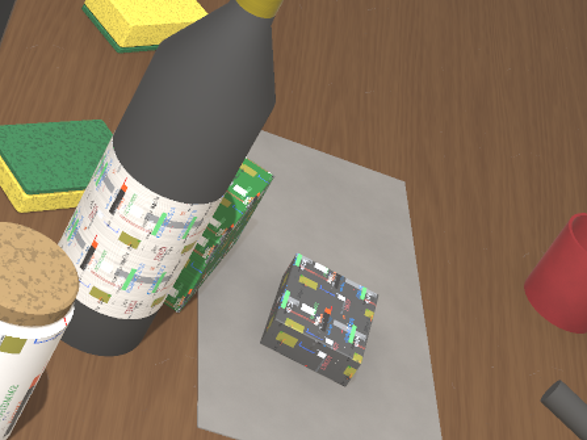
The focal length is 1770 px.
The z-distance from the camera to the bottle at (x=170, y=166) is 118 centimeters.
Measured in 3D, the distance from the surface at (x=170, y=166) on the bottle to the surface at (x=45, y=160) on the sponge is 23.3 centimeters.
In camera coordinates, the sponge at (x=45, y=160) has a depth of 138.4 centimeters.
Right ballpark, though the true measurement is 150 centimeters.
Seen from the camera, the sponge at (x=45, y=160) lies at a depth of 150 centimeters.
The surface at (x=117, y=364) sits 139.6 centimeters from the camera.
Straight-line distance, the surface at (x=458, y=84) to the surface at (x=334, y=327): 56.7 centimeters.
